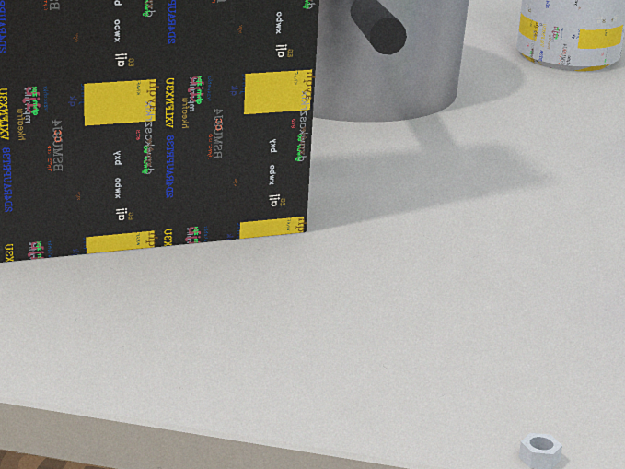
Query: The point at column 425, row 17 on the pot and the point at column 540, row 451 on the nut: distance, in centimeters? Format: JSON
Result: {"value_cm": 45.5}
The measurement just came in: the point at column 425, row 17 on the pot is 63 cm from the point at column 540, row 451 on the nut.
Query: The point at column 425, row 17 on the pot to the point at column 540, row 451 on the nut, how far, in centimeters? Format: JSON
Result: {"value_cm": 63}
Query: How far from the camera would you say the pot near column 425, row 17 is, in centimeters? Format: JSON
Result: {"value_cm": 138.8}
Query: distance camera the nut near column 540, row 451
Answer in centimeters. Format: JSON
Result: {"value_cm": 86.3}
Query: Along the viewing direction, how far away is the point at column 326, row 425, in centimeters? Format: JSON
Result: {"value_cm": 89.7}
